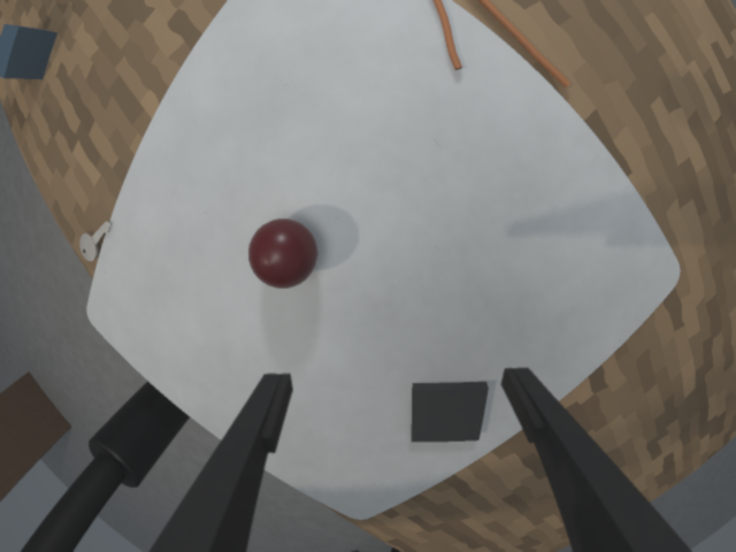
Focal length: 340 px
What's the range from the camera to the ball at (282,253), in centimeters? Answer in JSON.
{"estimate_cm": 15.7}
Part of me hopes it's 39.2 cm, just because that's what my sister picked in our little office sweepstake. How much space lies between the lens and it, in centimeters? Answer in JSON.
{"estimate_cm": 15.7}
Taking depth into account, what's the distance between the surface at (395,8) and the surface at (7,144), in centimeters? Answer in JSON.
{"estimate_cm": 199}
